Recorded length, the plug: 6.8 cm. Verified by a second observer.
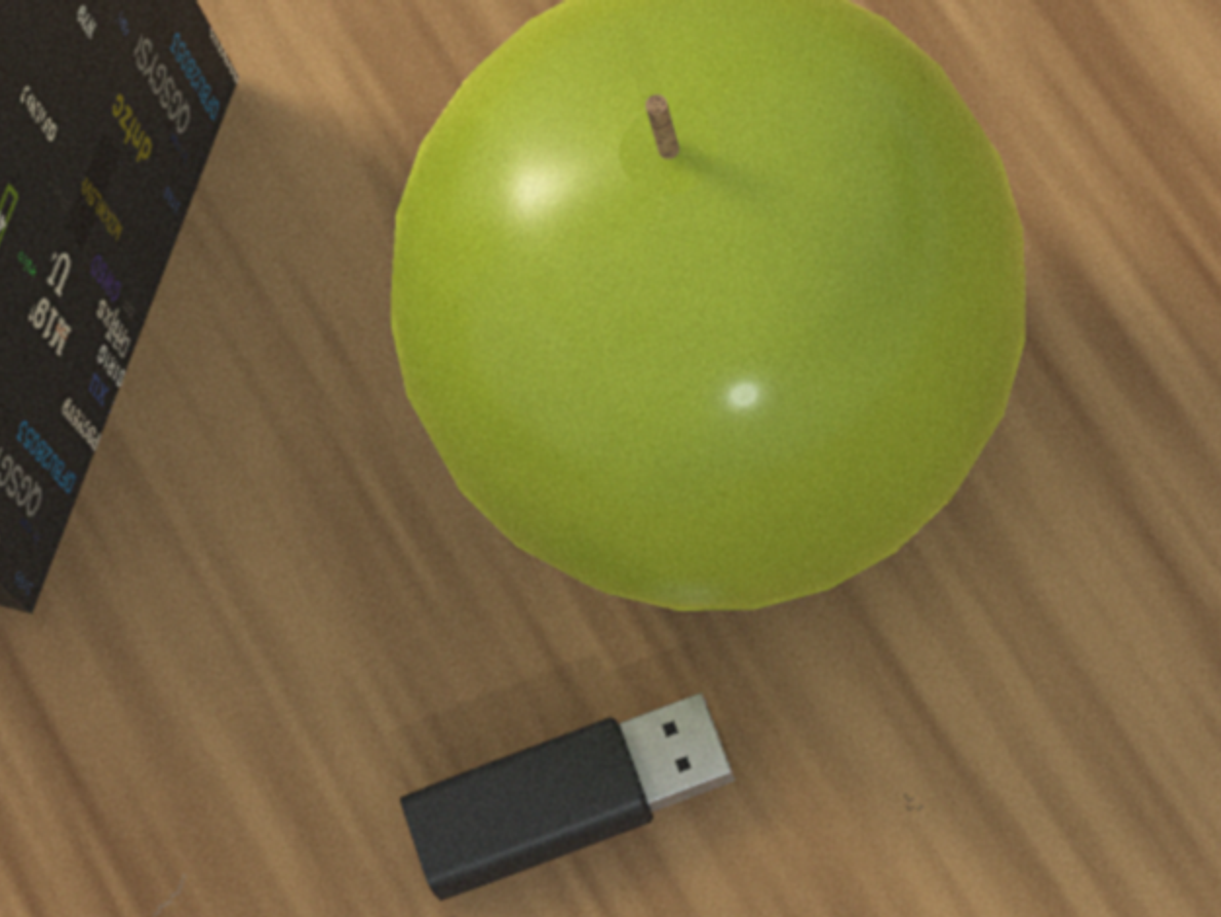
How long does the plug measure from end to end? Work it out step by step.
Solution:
Physical size = 6.8 cm (given)
So the length is 6.8 cm.
